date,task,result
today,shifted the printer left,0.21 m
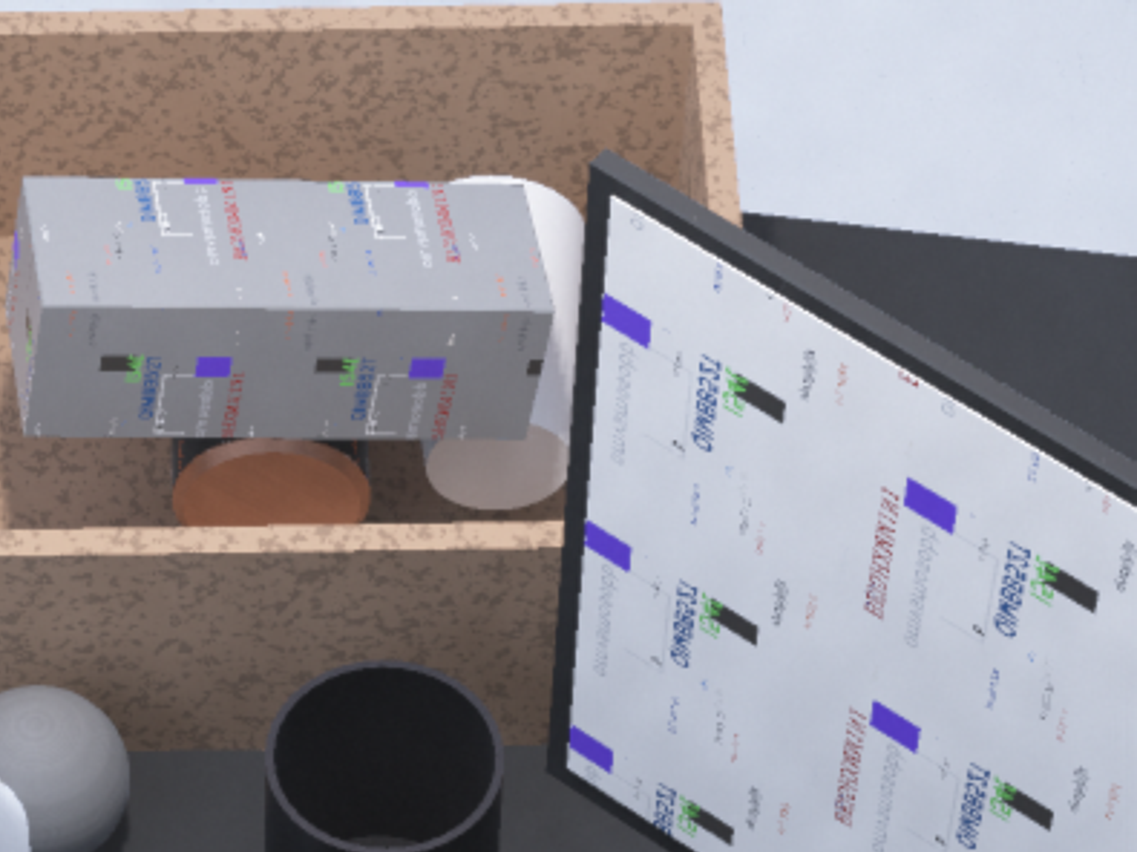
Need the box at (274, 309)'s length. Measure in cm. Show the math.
Depth: about 195.8 cm
Endpoints: (7, 306), (553, 310)
Span in the image = sqrt((553 - 7)^2 + (310 - 306)^2) = 546 px
Focal length: about 5440 px
Physical span = depth * span in the image / focal length = 195.8 * 546 / 5440 = 19.7 cm
